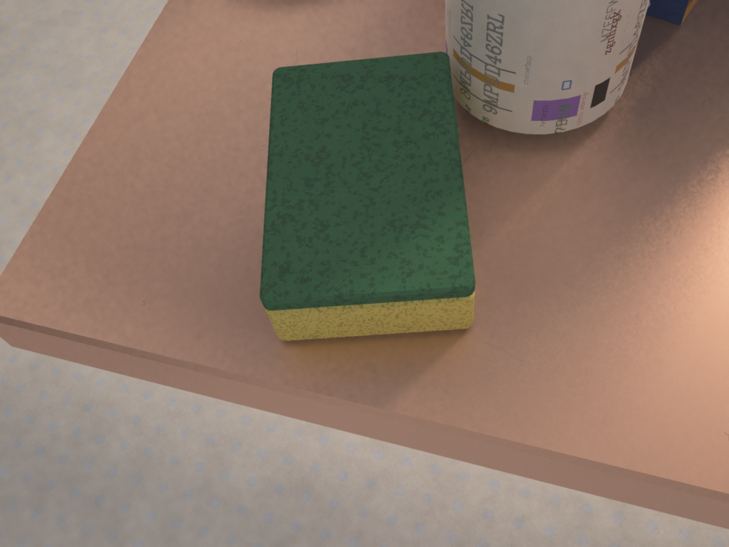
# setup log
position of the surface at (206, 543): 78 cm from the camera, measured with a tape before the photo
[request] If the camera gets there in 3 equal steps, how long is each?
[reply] 26 cm
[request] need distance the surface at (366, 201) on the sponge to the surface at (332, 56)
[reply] about 7.7 cm
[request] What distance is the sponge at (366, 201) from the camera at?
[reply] about 17.4 cm
